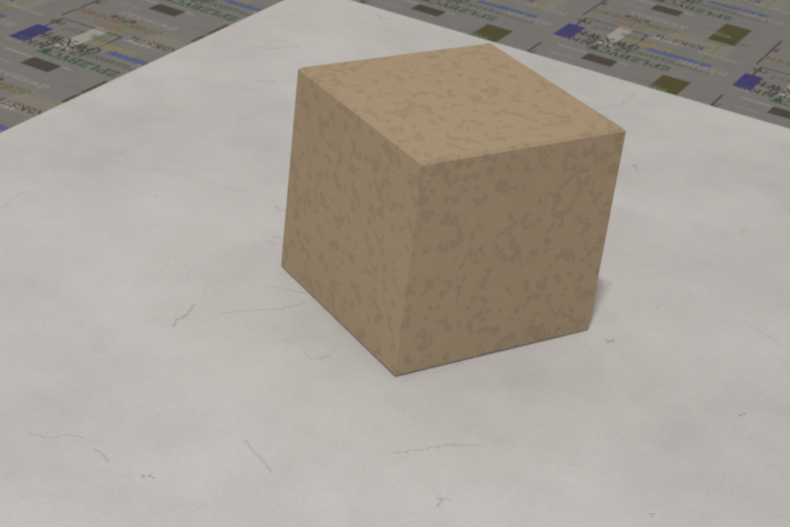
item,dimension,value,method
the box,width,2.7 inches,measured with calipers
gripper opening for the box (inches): 2.7
